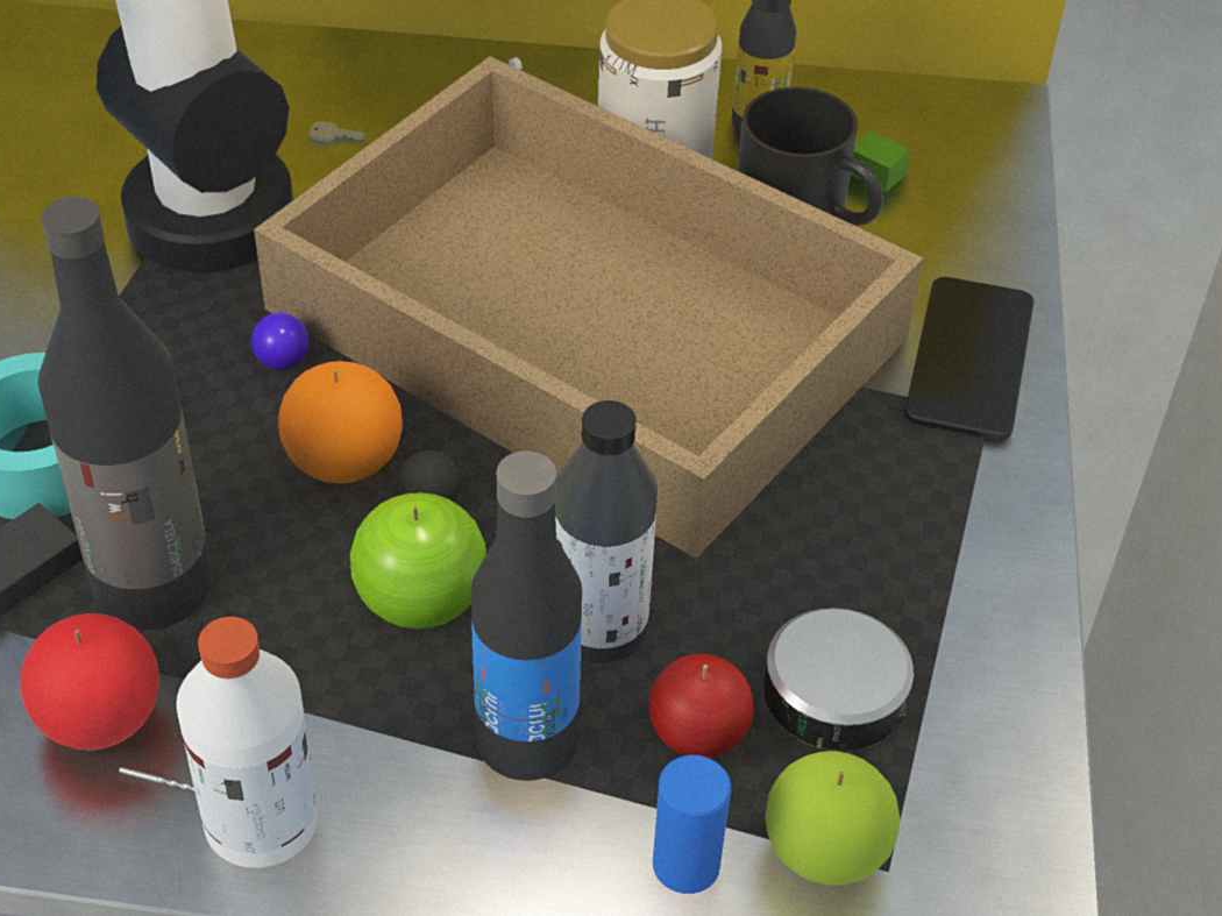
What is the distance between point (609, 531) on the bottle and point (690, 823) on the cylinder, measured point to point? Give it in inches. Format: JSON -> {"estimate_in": 6.8}
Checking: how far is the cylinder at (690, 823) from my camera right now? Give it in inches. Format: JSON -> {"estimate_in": 39.8}
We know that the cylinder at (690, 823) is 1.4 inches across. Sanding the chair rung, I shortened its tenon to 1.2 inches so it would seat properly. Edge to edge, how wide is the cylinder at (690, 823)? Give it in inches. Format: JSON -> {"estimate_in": 1.4}
